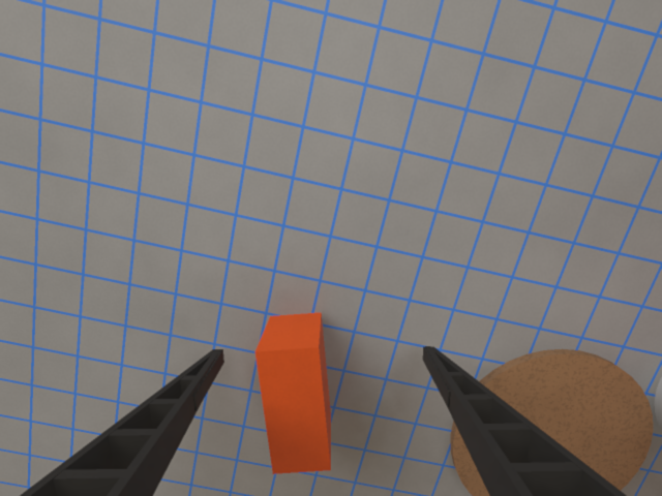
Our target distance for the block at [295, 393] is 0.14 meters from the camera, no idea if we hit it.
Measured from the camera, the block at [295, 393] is 0.12 meters away.
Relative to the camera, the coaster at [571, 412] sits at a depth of 0.151 meters.
